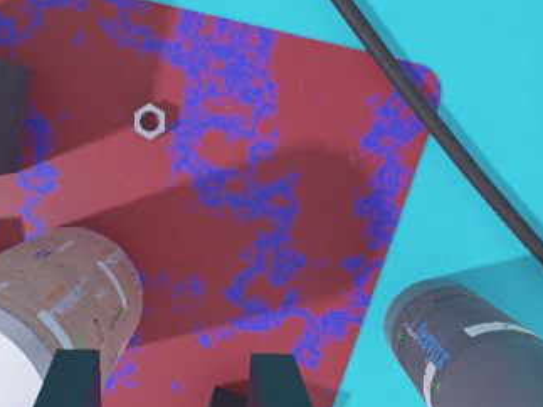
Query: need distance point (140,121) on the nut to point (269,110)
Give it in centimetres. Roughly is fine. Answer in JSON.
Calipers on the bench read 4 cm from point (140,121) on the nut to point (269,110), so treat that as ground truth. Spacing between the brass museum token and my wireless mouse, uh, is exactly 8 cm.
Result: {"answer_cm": 4}
